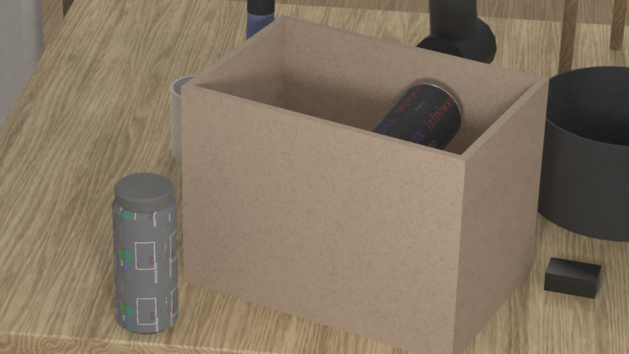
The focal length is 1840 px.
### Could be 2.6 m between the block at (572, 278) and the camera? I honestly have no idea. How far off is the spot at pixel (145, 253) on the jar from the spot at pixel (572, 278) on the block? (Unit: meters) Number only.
0.44

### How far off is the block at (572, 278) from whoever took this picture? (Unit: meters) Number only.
1.86

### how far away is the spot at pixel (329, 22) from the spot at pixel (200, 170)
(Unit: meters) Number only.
0.69

